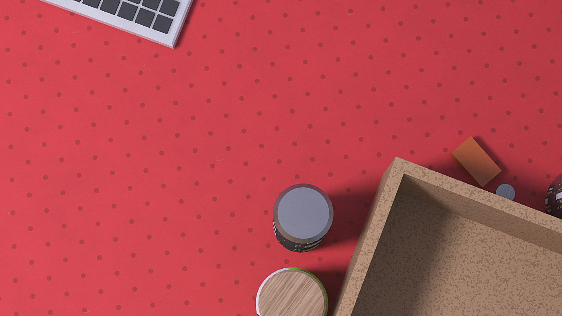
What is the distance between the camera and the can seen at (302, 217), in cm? 92
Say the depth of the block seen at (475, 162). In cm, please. 104.8
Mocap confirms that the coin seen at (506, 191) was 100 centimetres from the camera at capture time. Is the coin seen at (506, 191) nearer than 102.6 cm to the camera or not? Yes.
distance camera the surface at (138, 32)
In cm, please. 101.1
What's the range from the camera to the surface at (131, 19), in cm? 101
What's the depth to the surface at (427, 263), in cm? 98.9
